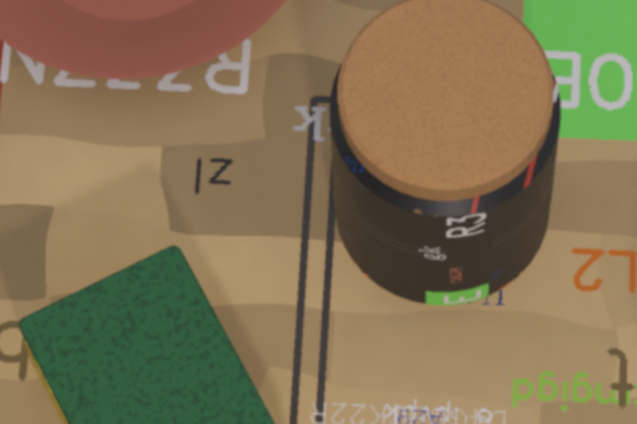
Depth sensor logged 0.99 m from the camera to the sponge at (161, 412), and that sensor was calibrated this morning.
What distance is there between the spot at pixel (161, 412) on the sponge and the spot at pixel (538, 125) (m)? about 0.152 m
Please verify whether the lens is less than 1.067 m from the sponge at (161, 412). yes
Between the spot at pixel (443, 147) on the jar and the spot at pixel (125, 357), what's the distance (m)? about 0.129 m
